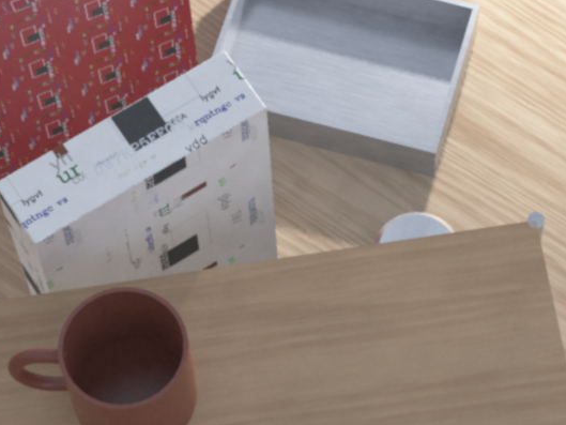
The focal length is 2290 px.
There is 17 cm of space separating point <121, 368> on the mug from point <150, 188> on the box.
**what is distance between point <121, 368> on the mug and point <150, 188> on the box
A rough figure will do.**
According to the information above, 17 cm.

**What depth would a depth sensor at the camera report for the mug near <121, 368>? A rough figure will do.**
Depth: 211 cm.

